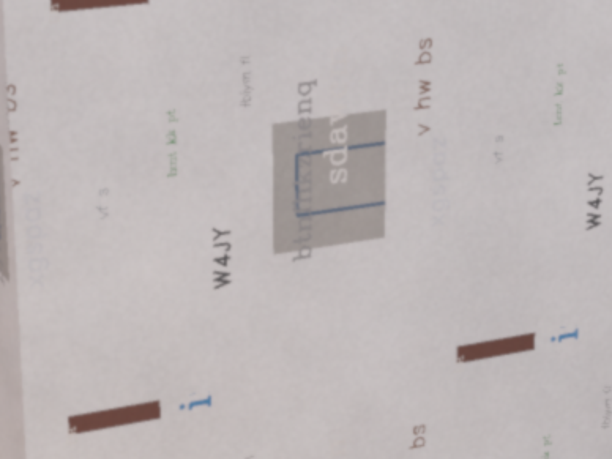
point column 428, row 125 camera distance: 10.1 inches
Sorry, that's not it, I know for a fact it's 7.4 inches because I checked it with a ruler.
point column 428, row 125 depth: 7.4 inches
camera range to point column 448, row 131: 7.4 inches
